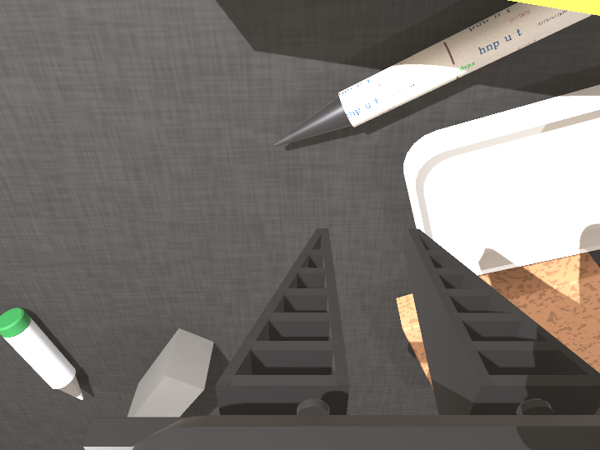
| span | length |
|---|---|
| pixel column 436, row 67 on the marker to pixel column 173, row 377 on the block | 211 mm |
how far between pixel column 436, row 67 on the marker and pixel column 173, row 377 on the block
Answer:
Straight line: 211 mm.
